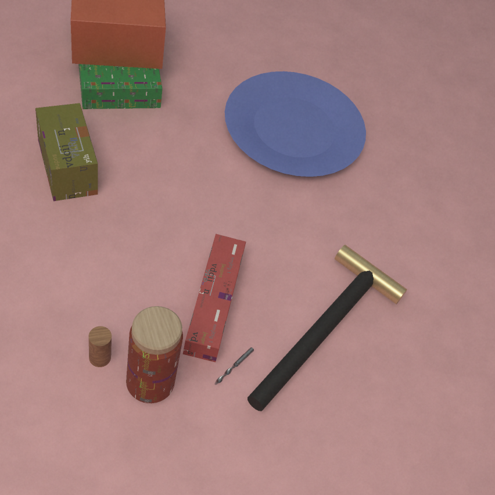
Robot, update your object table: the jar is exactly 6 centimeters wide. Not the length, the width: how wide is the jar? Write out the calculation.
Actual size ≈ 6.0 cm (your figure)
So the width is 6.0 cm.
